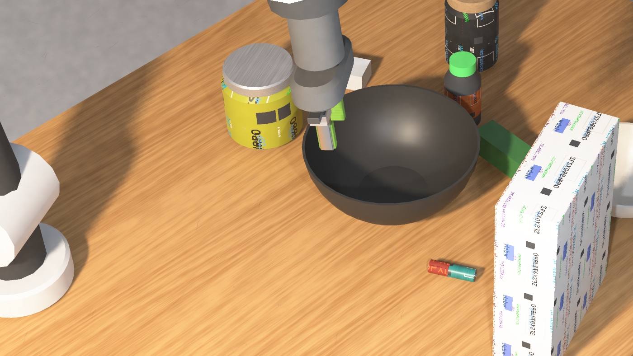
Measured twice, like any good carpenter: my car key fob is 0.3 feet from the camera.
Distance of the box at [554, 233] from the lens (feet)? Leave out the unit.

4.6

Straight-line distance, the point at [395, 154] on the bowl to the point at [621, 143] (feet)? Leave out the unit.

0.8

